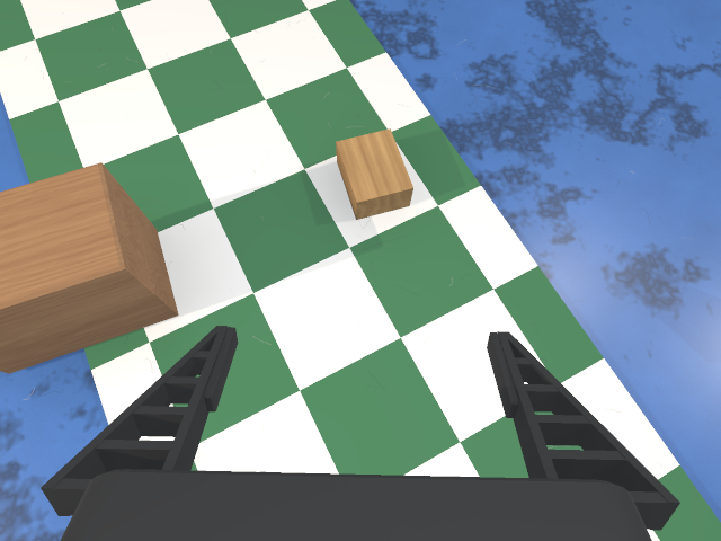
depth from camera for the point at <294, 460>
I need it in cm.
22 cm.
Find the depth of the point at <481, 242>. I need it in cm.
26.2 cm.
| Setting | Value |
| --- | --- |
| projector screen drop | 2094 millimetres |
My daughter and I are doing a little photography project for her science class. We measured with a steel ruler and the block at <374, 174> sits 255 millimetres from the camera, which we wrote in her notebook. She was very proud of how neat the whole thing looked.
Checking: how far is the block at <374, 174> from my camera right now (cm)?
25.5 cm.
